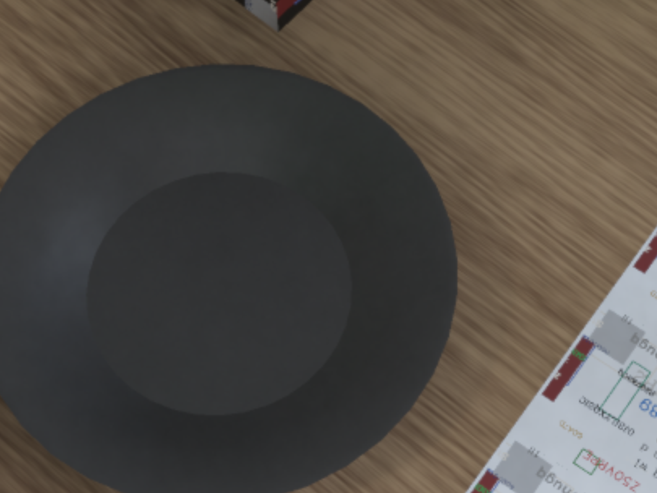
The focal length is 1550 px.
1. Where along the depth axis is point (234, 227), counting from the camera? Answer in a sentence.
Point (234, 227) has a depth from the camera of 54.9 cm.
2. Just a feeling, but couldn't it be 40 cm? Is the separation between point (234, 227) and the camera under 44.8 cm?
nope
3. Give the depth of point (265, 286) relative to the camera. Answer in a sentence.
The depth of point (265, 286) is 53.9 cm.
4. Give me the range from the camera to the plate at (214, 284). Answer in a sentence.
The plate at (214, 284) is at a depth of 54 cm.
